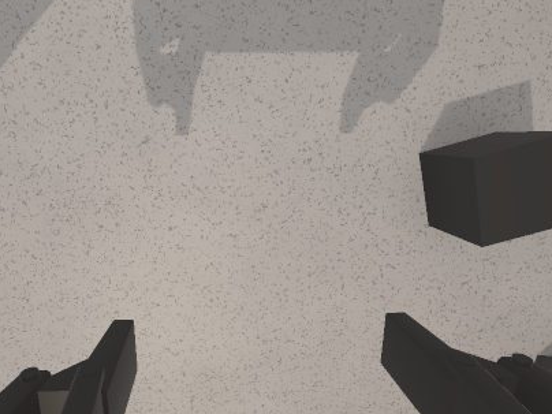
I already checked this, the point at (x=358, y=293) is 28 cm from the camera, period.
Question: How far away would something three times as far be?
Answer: 84 cm.

